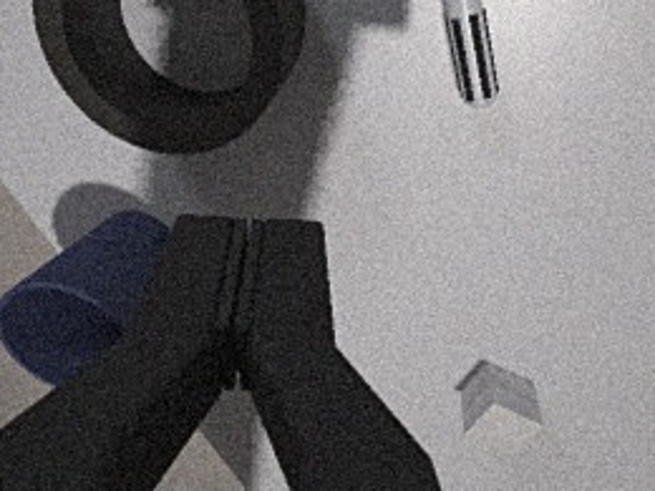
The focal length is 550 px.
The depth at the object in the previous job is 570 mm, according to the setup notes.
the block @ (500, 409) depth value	312 mm
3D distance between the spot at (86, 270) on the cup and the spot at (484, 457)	280 mm
